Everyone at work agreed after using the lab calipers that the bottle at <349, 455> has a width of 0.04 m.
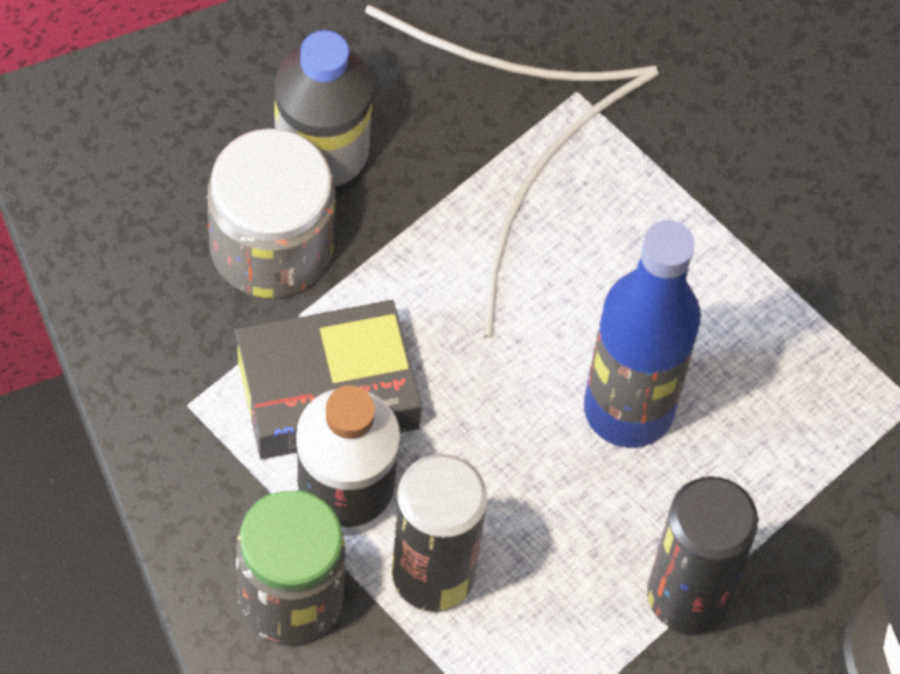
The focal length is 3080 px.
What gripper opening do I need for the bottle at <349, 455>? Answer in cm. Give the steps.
True size = 4.0 cm (as stated)
There's nothing to calculate: the width is 4.0 cm.
